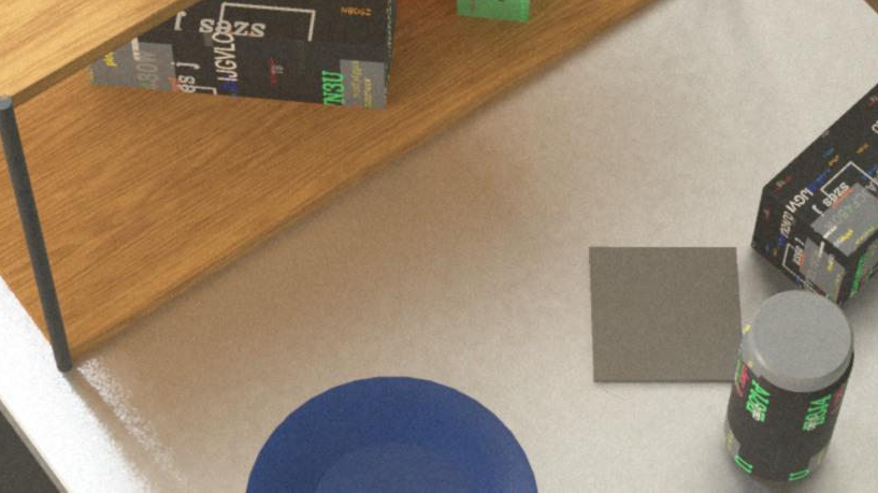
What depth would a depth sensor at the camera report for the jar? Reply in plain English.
Estimated at 1.56 m.
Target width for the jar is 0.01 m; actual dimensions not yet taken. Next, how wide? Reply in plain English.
Around 0.06 m across.
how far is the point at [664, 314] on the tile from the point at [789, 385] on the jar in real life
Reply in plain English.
0.17 m
